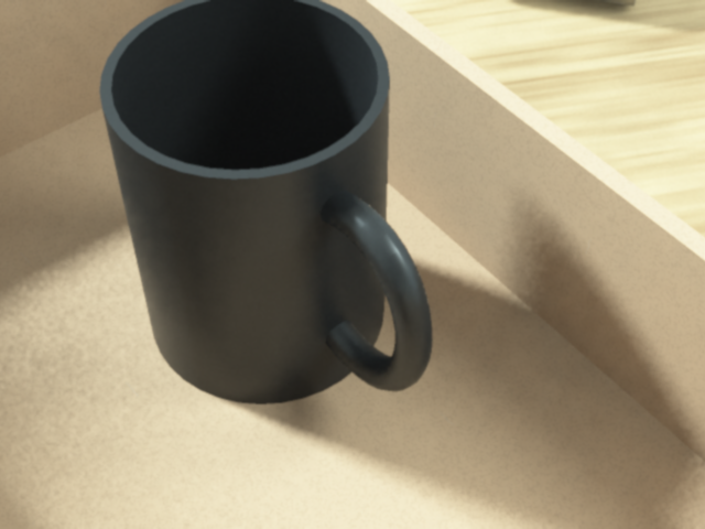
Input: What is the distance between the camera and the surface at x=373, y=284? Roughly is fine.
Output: 14 in
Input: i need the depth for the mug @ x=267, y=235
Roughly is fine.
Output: 12 in
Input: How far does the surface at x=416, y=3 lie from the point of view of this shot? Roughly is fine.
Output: 19 in
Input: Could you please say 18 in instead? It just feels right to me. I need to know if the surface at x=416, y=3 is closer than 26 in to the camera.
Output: yes
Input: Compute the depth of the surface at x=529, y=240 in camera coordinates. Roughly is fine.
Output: 14 in
